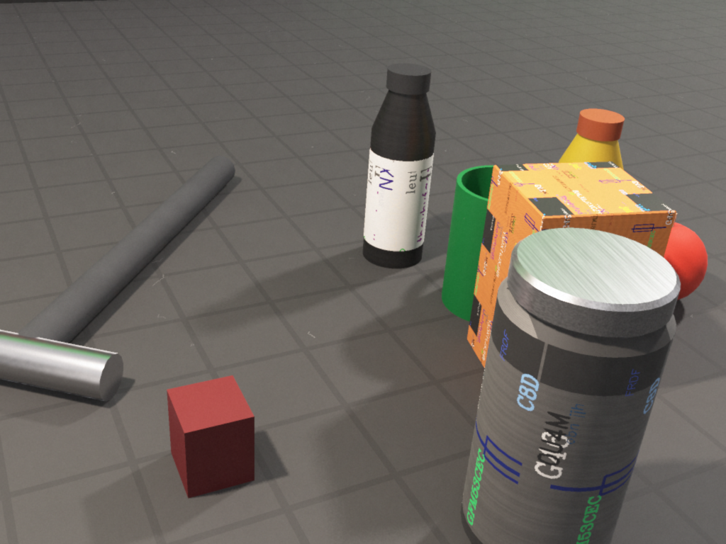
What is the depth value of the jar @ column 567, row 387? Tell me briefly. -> Somewhere near 30.4 centimeters.
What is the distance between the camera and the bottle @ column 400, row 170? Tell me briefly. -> Approximately 56.4 centimeters.
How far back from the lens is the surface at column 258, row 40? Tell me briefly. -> Maybe 116.2 centimeters.
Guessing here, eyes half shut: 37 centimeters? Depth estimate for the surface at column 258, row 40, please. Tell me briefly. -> It's about 116.2 centimeters away.
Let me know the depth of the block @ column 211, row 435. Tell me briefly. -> About 37.9 centimeters from the camera.
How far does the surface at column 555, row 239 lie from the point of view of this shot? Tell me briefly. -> Somewhere near 33.1 centimeters.
